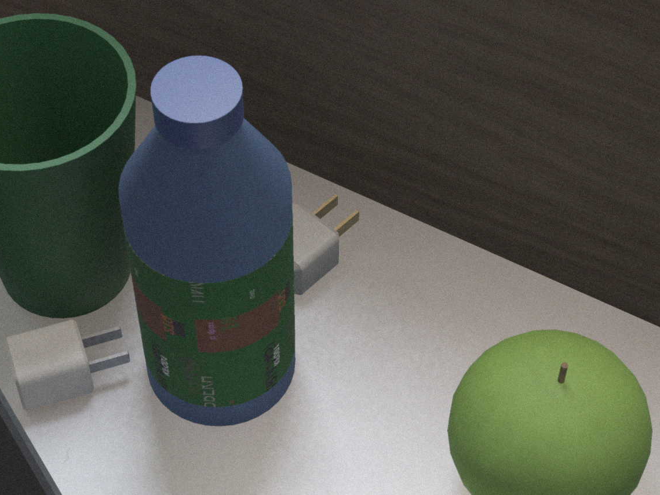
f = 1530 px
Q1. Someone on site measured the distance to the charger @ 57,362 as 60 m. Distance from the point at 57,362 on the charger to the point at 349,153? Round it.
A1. 16 centimeters.

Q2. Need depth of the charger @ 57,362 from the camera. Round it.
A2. About 60 centimeters, going by the photo. Is 60 m a typo?

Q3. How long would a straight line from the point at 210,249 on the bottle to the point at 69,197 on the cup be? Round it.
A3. 8 centimeters.

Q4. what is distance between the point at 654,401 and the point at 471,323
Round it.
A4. 8 centimeters.

